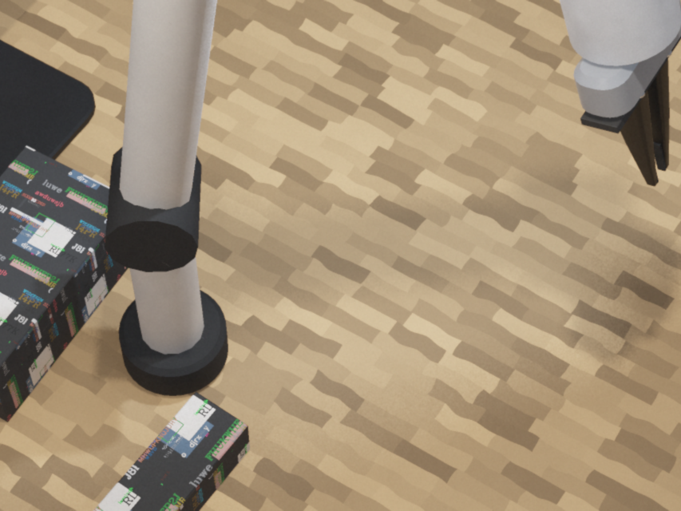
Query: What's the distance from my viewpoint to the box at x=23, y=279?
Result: 116.9 centimeters
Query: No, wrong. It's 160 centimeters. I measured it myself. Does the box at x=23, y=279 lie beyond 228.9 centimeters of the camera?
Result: no
